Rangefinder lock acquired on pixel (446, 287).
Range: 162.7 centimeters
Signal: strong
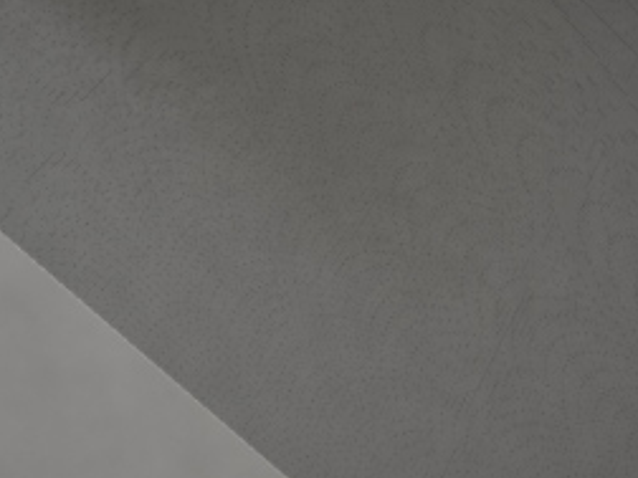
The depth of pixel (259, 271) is 143.1 centimeters.
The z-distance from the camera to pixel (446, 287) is 162.7 centimeters.
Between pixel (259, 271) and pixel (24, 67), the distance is 47.1 centimeters.
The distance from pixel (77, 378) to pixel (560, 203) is 159.7 centimeters.
